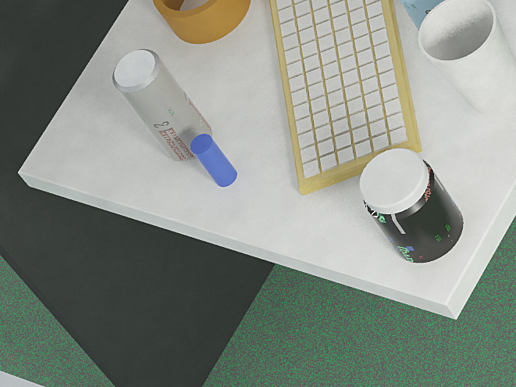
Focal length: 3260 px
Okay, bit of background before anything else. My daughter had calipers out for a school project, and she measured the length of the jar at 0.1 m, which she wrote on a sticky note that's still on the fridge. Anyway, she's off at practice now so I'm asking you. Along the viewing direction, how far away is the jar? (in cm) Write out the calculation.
Real span = 10.0 cm (your figure)
Edges: (377, 155), (444, 254)
Apparent span = √((444 - 377)² + (254 - 155)²) = 120 px
Depth = focal length × real span / apparent span = 3260 × 10.0 / 120 = 271.7 cm
